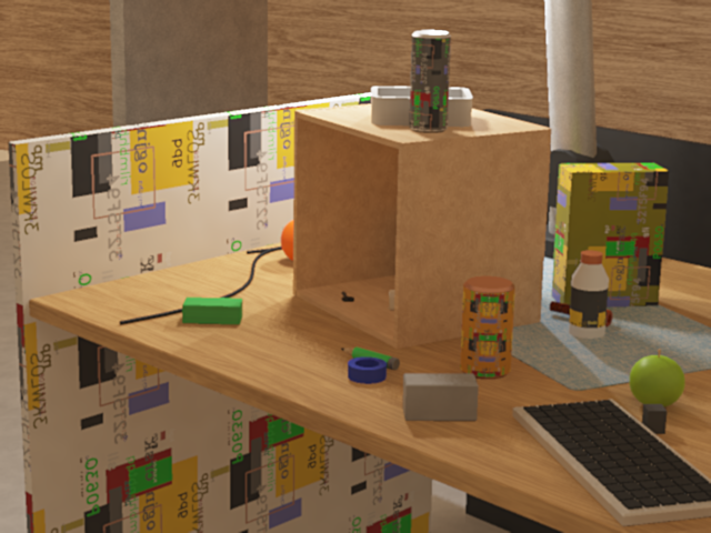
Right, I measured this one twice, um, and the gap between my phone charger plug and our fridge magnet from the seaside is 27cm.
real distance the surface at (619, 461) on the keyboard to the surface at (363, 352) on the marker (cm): 45
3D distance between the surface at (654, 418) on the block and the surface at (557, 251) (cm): 54
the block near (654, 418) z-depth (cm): 162
